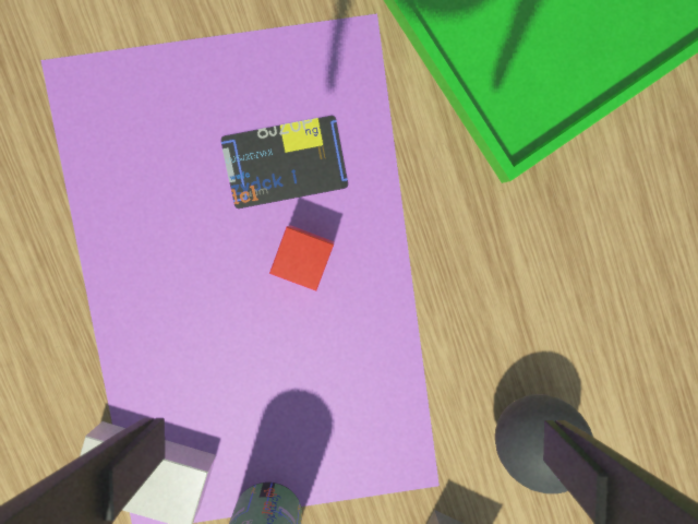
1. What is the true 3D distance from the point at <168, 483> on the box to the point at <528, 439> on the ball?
255 mm
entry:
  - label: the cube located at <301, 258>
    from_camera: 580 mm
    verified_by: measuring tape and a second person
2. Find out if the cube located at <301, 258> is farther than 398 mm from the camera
yes
